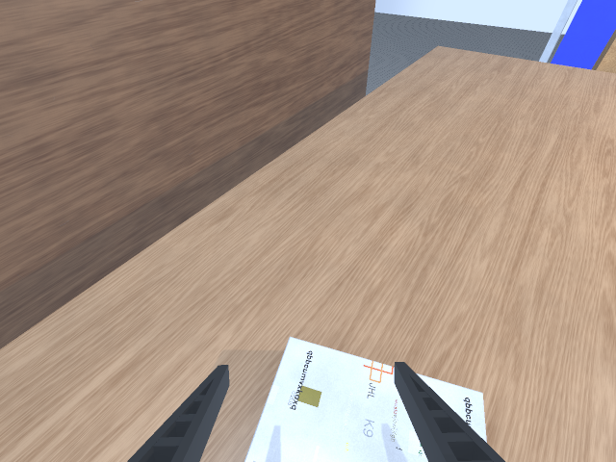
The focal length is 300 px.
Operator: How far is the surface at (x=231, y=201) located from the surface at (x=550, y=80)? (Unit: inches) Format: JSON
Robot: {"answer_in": 28.5}
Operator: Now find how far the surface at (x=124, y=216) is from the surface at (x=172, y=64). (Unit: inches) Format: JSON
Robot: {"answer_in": 10.5}
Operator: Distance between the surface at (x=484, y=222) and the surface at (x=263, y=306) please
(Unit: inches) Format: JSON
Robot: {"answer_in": 10.7}
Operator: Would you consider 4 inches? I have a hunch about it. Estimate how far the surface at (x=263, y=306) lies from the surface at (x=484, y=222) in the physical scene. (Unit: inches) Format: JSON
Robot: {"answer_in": 10.7}
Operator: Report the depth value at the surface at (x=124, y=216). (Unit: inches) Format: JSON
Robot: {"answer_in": 20.8}
